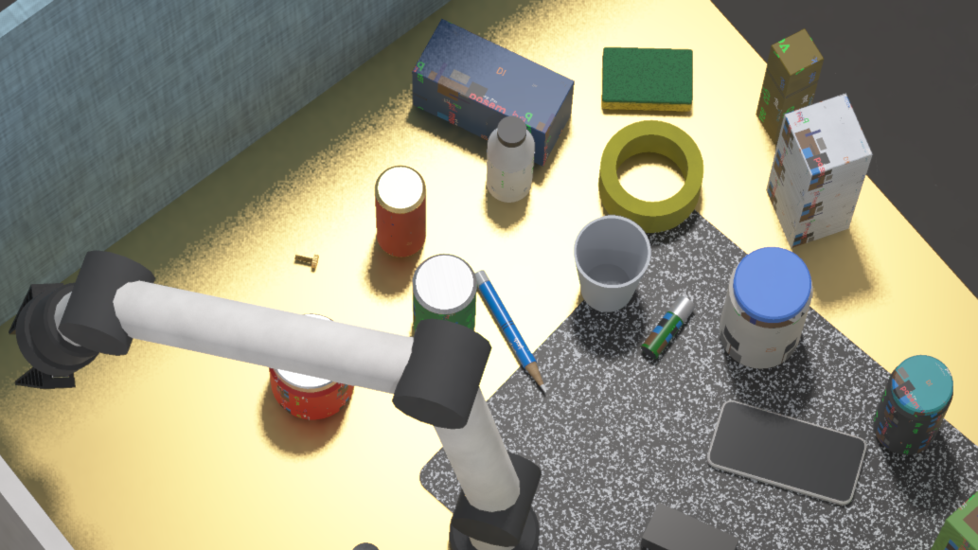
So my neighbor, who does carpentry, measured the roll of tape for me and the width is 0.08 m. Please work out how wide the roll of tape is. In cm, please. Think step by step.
True span ≈ 8.0 cm, as given
Answer: 8.0 cm
